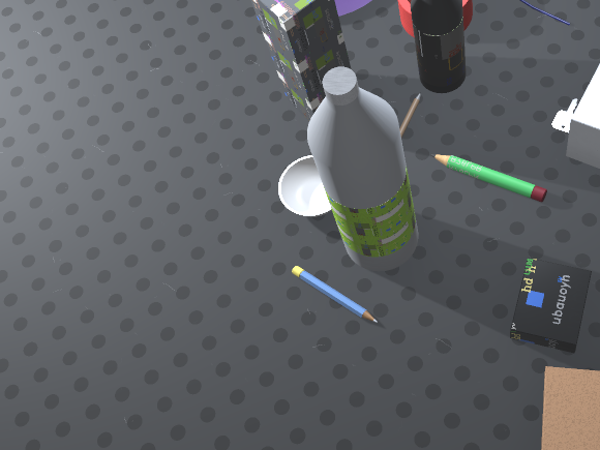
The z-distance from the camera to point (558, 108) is 106 cm.
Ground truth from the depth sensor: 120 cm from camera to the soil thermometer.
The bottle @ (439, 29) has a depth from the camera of 99.4 cm.
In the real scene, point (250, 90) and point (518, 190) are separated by 38.3 cm, point to point.
